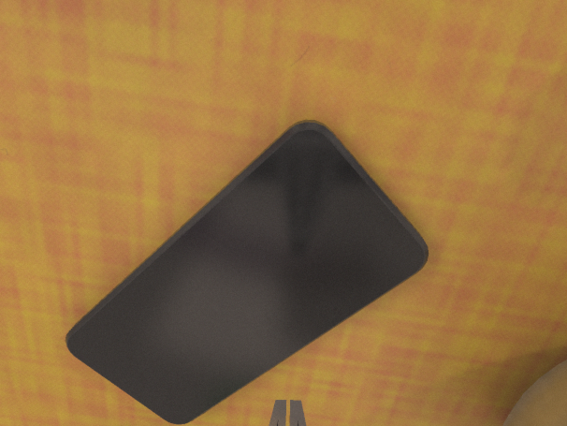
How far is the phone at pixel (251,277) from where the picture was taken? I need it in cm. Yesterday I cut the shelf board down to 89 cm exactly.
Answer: In camera coordinates, the phone at pixel (251,277) has a depth of 13.2 cm.
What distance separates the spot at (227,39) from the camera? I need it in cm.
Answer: The spot at (227,39) sits 10.9 cm from the camera.
